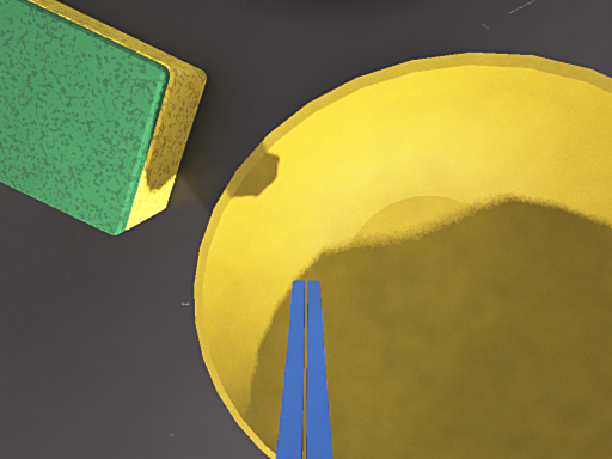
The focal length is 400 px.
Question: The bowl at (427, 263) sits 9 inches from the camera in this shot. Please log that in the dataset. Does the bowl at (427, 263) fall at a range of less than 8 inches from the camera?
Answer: nope

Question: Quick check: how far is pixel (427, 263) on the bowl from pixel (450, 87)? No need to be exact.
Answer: roughly 4 inches

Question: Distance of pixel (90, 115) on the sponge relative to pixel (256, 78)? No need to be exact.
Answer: roughly 3 inches

